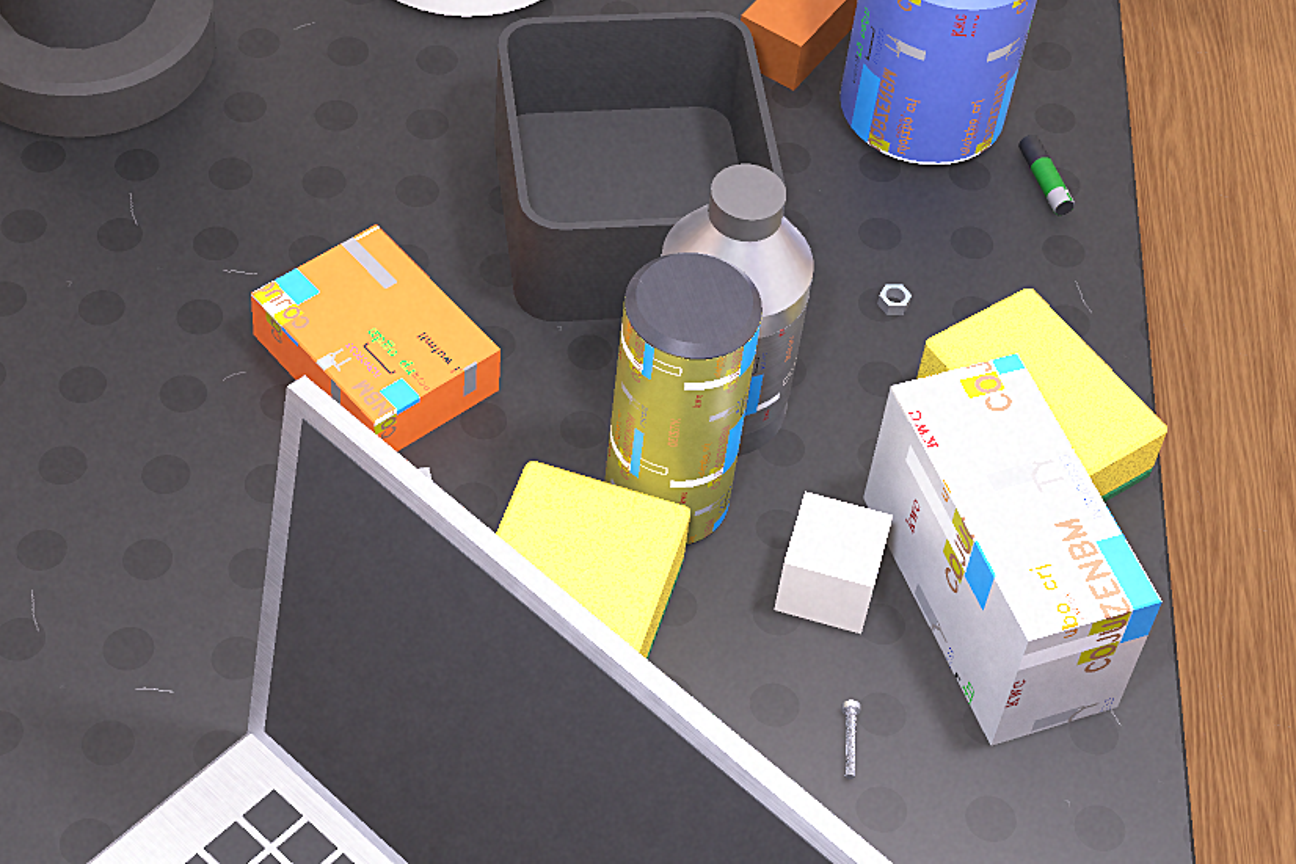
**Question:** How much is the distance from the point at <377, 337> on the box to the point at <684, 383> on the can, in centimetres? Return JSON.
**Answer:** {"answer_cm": 17.1}

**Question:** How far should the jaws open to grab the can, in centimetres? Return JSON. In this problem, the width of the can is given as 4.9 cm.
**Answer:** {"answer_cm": 4.9}

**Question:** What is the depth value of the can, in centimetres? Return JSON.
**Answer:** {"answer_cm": 93.9}

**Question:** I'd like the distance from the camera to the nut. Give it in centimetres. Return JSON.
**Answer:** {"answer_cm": 111.7}

